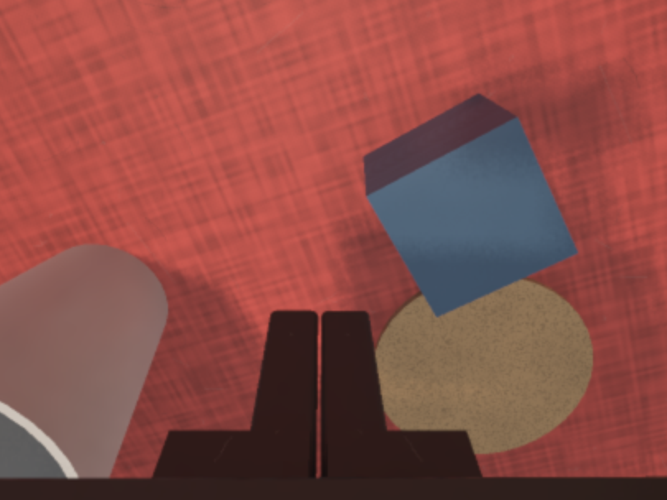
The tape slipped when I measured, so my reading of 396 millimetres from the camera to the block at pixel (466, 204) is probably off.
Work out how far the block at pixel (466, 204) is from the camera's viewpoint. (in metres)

0.157 m

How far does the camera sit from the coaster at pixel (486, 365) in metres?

0.237 m

